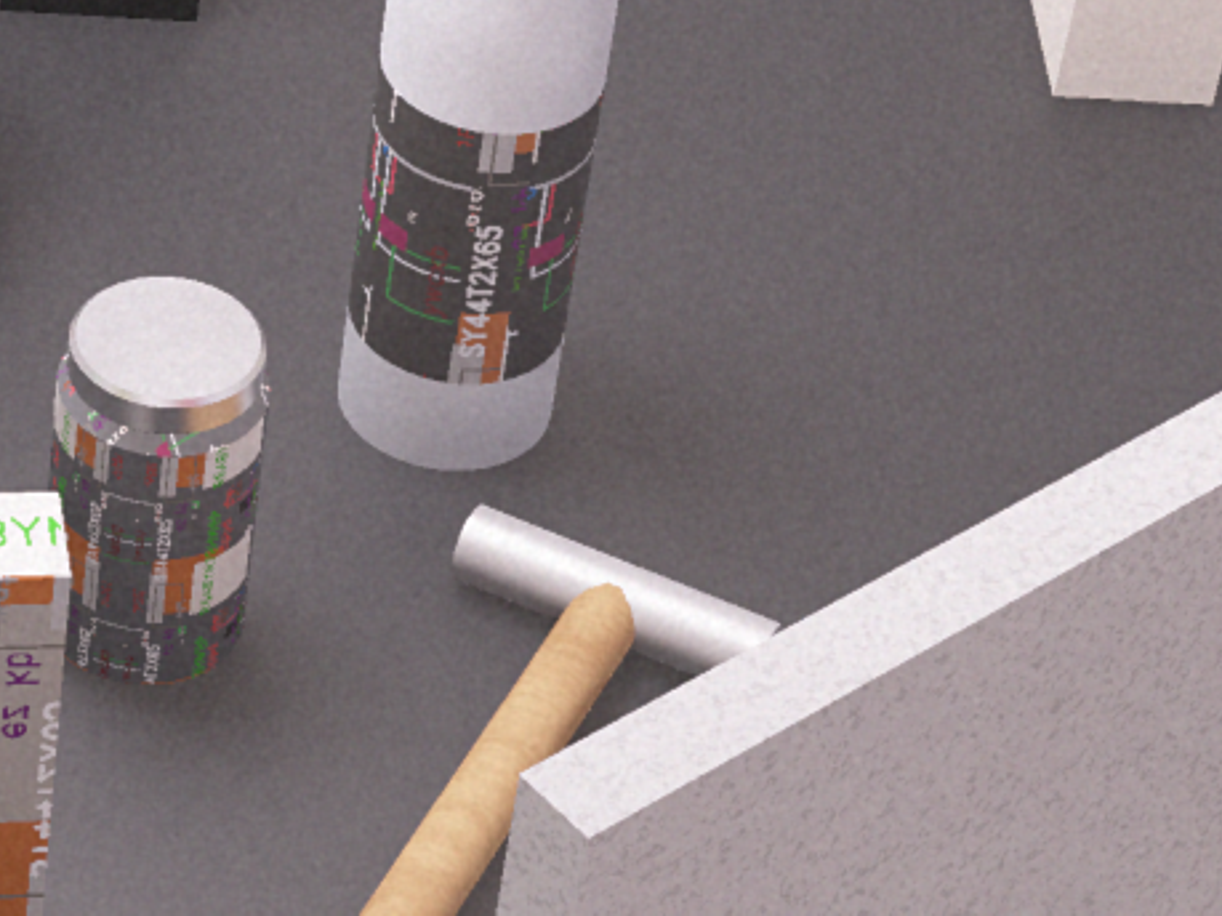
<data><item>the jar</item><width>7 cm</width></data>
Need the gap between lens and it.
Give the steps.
Actual span = 7.0 cm (your figure)
Endpoints: (49, 472), (256, 489)
Apparent span = sqrt((256 - 49)**2 + (489 - 472)**2) = 208 px
Focal length ~ 5020 px
Distance from the camera = focal length * actual span / apparent span = 5020 * 7.0 / 208 = 168.9 cm
